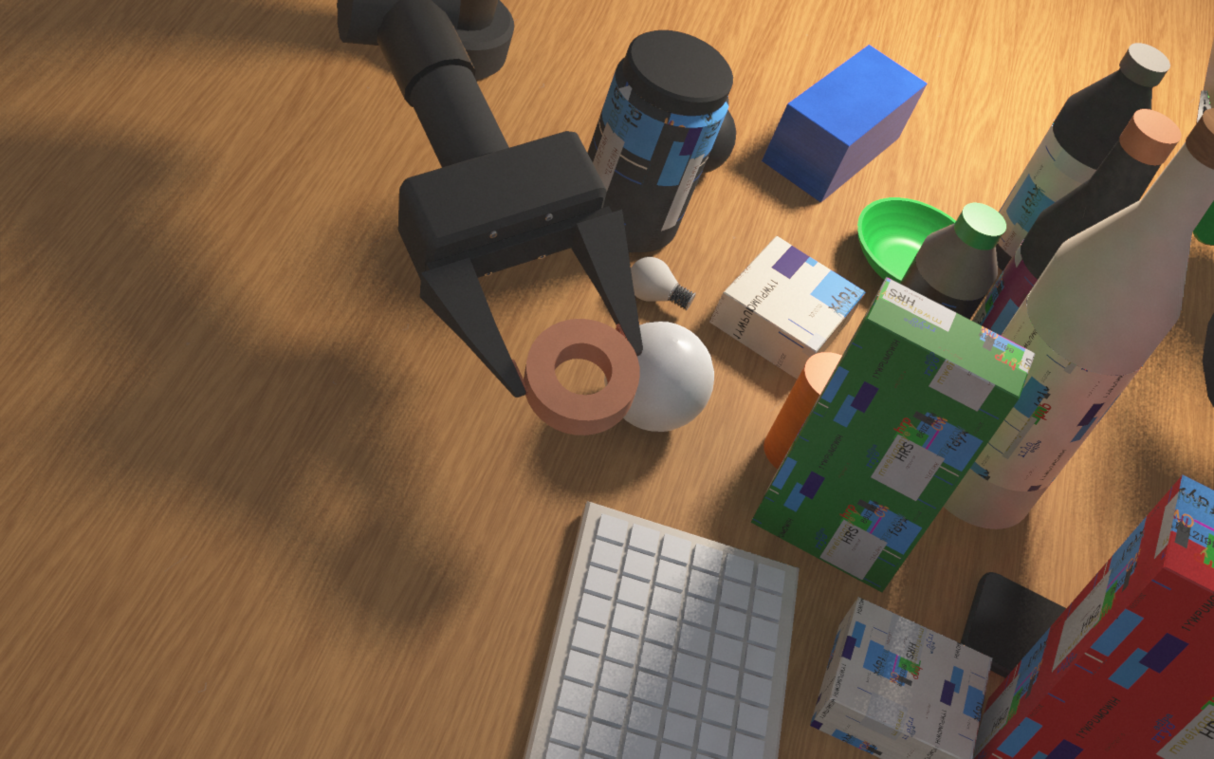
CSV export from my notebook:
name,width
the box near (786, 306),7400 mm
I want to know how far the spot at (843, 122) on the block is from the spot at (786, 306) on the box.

Approximately 183 mm.

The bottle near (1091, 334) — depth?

I'd say 878 mm.

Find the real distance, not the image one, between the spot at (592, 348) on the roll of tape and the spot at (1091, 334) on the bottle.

It comes to 276 mm.

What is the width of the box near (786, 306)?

That 7400 mm doesn't fit this picture. I'd estimate 76 mm.

